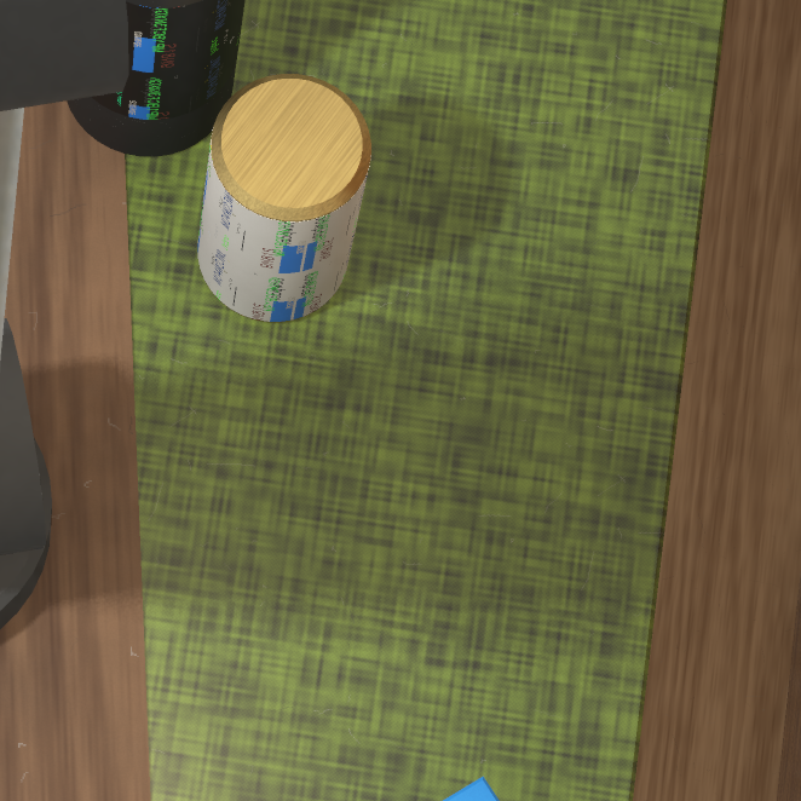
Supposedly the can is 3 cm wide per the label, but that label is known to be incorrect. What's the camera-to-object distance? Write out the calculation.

True size ≈ 6.4 cm
Edges: (205, 182), (359, 213)
Apparent size = √((359 - 205)² + (213 - 182)²) = 157 px
Focal length ≈ 3960 px
Depth = focal length · true size / apparent size = 3960 · 6.4 / 157 = 161.4 cm
